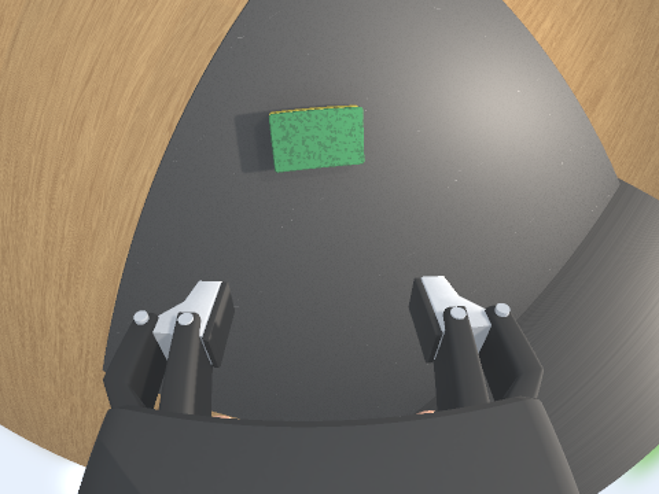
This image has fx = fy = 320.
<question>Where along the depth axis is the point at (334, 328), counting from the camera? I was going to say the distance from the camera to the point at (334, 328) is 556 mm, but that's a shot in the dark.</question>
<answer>532 mm</answer>
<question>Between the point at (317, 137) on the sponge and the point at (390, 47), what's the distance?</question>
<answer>145 mm</answer>
